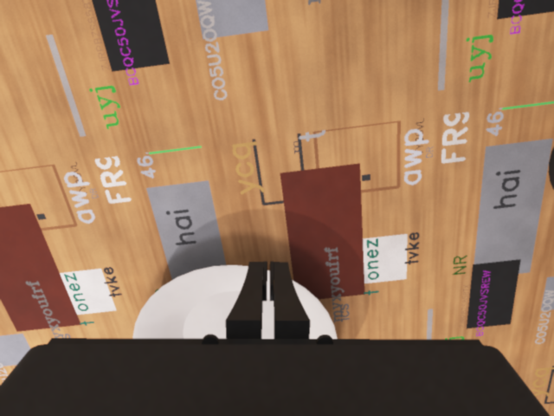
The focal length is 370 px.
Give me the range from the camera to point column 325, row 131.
Approximately 10.4 in.

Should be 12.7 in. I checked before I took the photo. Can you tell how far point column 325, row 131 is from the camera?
According to the information above, 12.7 in.

